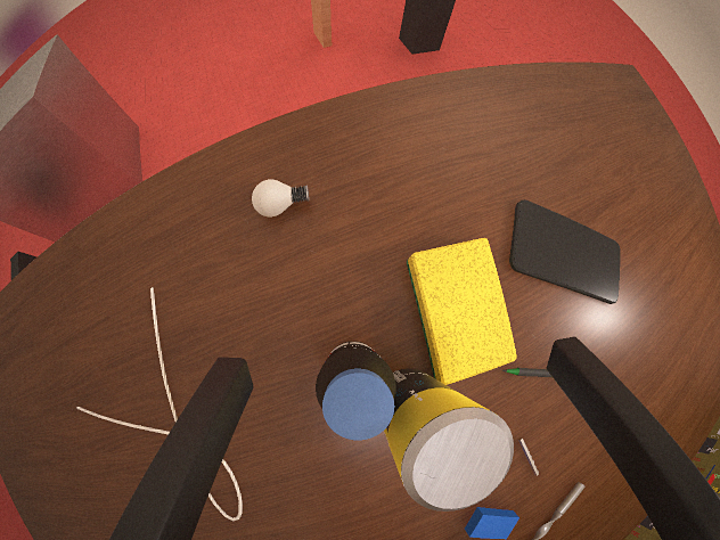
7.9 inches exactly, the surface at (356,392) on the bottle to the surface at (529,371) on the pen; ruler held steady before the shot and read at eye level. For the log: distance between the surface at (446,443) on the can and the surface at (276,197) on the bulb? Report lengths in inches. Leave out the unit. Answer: 8.2
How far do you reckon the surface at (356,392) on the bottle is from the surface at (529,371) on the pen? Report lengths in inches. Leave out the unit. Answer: 7.9
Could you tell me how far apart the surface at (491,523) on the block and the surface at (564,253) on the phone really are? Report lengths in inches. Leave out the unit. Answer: 10.9
